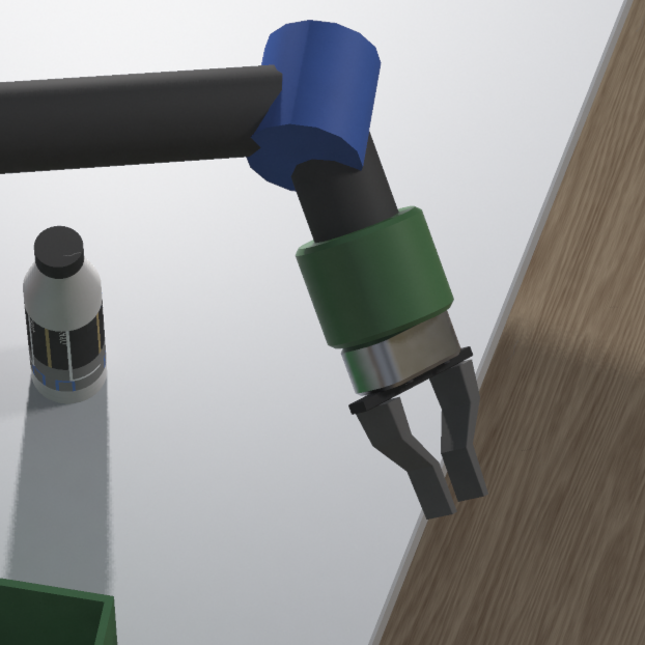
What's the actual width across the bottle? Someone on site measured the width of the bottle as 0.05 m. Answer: The width across the bottle works out to 0.05 m.
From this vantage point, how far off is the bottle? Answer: The z-distance from the camera to the bottle is 2.5 m.
